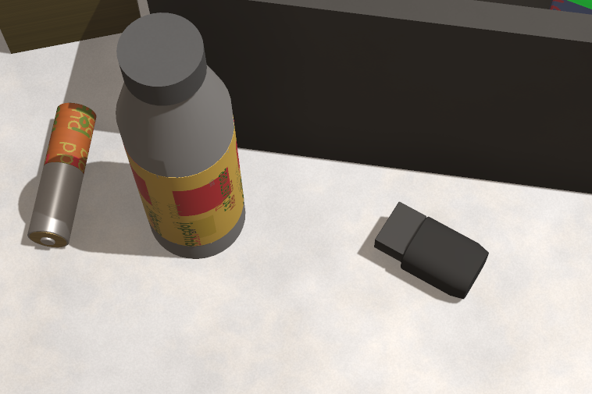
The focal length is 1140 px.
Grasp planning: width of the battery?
About 1.8 centimetres
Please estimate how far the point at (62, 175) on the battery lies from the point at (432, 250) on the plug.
About 16.7 centimetres
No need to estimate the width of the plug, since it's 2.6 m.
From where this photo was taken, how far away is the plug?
About 49.1 centimetres
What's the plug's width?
I think there's been a mix-up: it looks like 2.6 centimetres, not 2.6 m.
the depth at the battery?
About 50.7 centimetres
